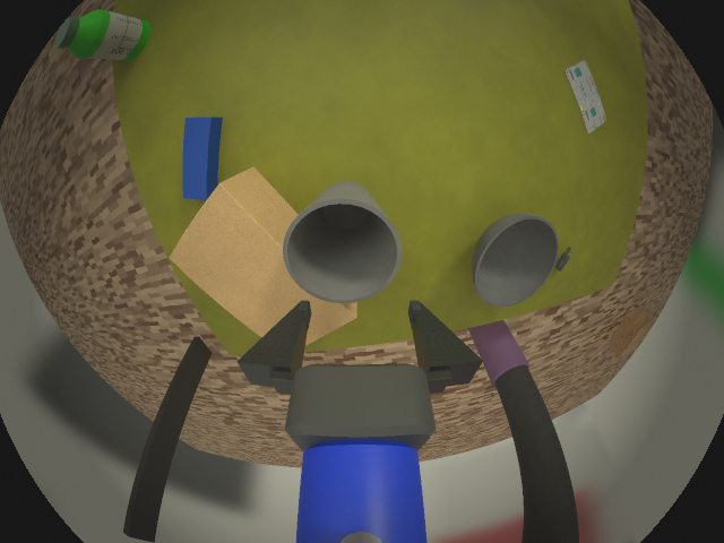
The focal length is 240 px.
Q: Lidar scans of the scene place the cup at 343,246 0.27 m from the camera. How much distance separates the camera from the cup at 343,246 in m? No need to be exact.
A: 0.27 m
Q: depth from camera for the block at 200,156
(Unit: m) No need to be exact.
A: 0.21 m
